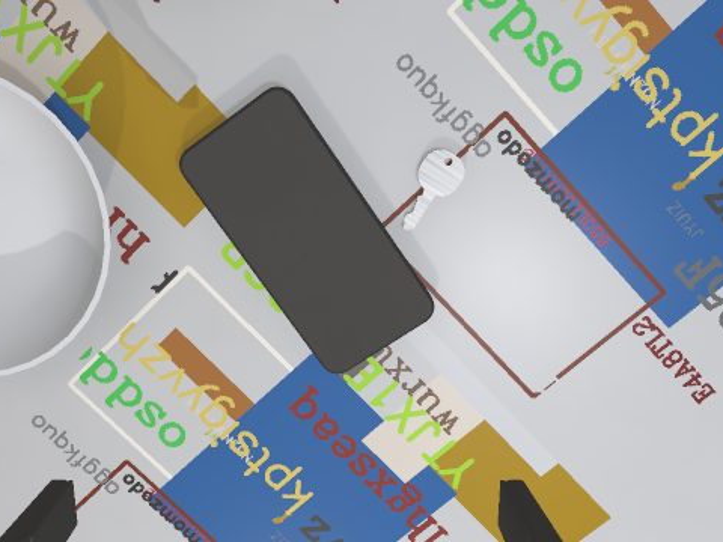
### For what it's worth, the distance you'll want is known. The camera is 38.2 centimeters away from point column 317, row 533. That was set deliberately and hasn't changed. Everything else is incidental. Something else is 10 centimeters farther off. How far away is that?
48.2 centimeters

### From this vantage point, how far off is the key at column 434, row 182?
33.2 centimeters

